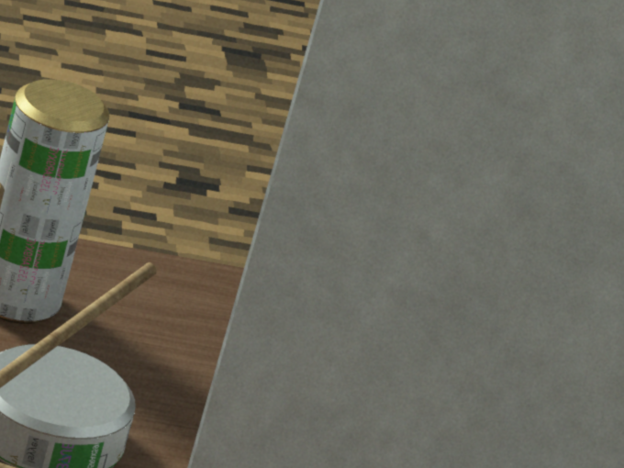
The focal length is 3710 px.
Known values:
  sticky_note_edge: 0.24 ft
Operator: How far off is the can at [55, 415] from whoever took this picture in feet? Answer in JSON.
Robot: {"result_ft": 6.4}
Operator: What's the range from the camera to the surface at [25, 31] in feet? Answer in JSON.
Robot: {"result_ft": 13.8}
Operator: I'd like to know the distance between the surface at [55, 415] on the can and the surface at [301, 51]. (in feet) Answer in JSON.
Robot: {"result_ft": 7.9}
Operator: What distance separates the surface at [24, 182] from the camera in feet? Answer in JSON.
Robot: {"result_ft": 6.7}
